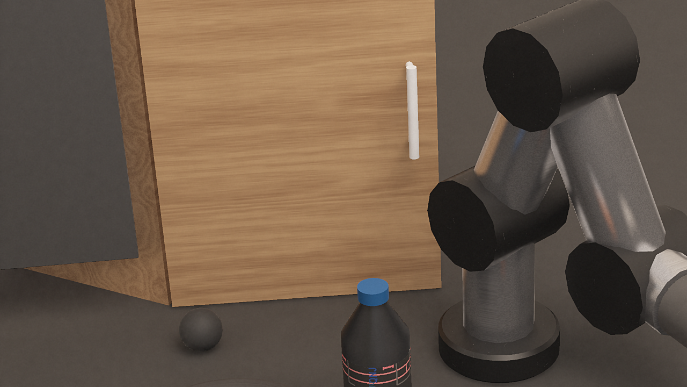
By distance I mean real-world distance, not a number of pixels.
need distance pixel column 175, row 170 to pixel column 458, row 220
around 1.1 feet
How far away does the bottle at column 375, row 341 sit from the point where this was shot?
around 4.7 feet
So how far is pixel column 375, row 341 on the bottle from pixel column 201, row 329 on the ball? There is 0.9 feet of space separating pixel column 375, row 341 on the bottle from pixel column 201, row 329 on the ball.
0.9 feet
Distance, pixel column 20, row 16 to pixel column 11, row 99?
around 0.3 feet
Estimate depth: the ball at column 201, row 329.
around 5.3 feet
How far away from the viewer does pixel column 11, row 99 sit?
around 5.1 feet
